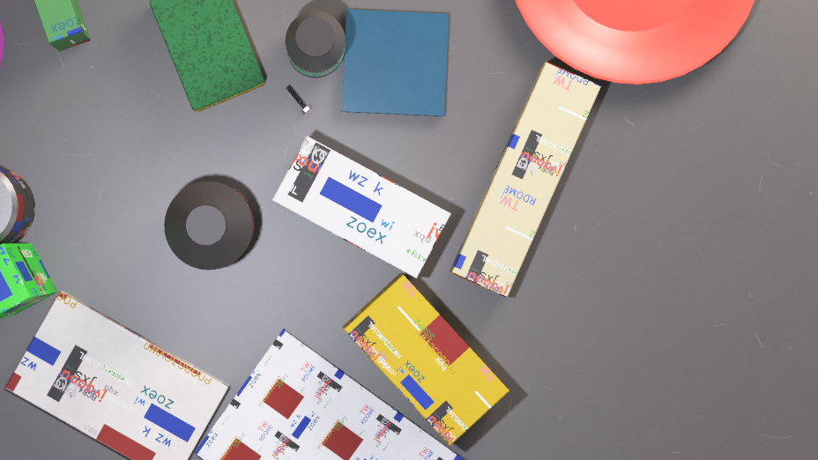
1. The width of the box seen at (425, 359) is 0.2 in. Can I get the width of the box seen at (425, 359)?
It looks closer to 0.2ft, so I'd double-check that 0.2 in.
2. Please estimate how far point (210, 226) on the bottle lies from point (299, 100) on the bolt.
0.6ft
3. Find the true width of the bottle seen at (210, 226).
0.2ft
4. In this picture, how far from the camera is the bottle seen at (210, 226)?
5.9ft
